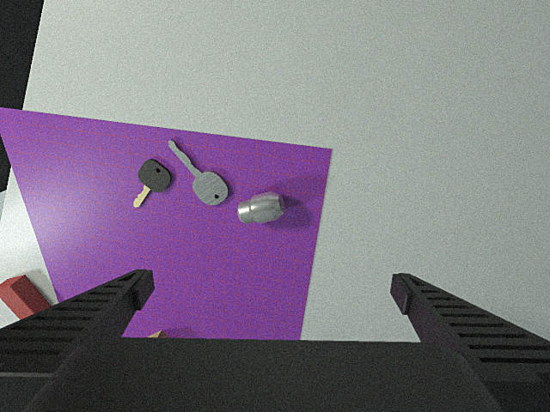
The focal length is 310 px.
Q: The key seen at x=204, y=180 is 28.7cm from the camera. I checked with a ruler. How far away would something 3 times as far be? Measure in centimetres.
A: Going by the figure you gave, it's 86.1 cm.
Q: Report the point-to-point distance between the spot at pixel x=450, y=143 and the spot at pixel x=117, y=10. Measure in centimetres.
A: Straight line: 27.5 cm.
